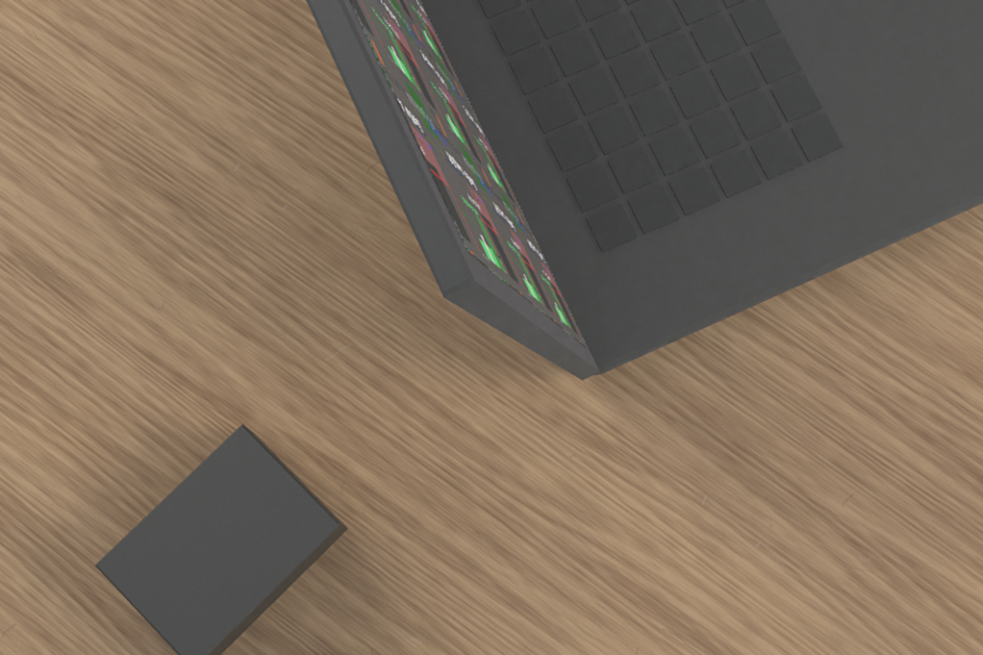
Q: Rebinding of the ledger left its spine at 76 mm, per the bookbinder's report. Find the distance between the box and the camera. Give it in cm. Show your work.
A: Actual size ≈ 7.8 cm
Edges: (146, 620), (297, 476)
Size in the image = √((297 - 146)² + (620 - 476)²) = 209 px
Focal length ≈ 1130 px
Distance = focal length · actual size / size in the image = 1130 · 7.8 / 209 = 42.2 cm
